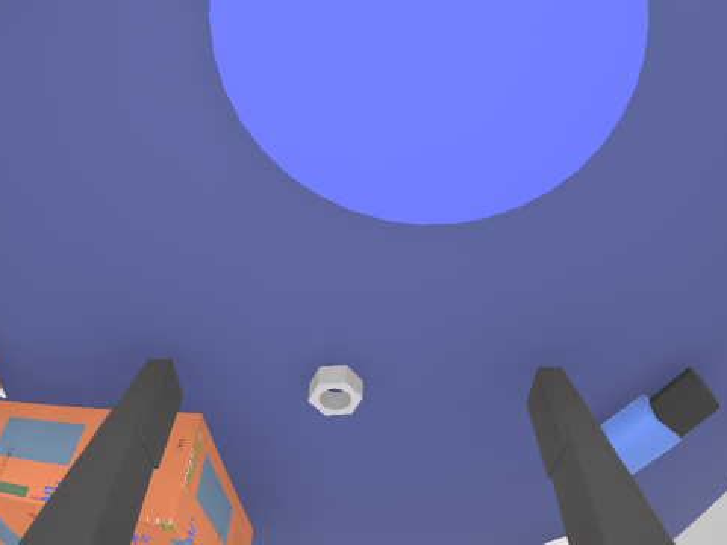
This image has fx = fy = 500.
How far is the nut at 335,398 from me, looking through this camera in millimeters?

approximately 137 mm

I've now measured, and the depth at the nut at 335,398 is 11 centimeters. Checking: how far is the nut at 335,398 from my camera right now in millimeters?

110 mm

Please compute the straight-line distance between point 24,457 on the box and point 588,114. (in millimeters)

approximately 145 mm

